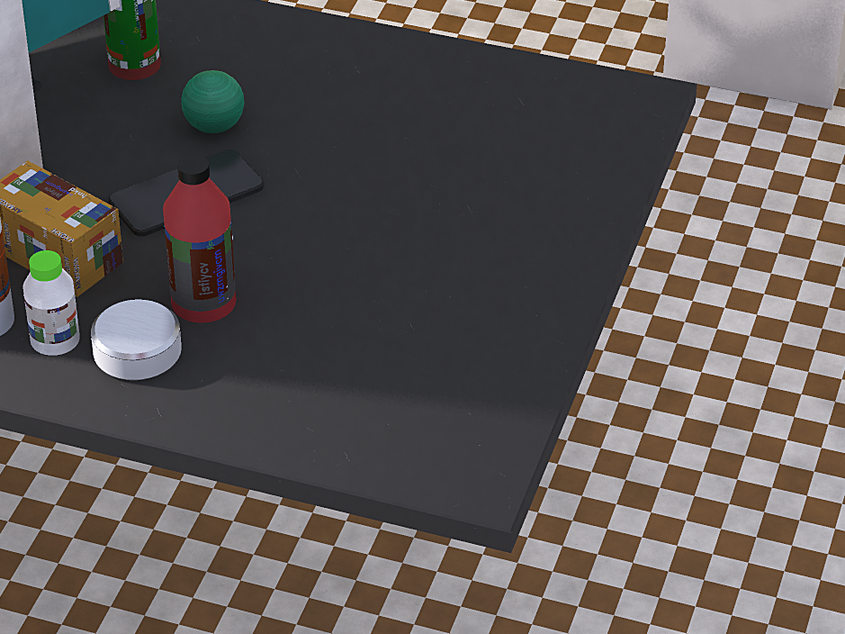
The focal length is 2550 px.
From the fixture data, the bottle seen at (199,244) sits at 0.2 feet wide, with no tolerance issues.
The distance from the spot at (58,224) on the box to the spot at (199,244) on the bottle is 0.5 feet.
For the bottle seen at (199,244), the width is 0.2 feet.
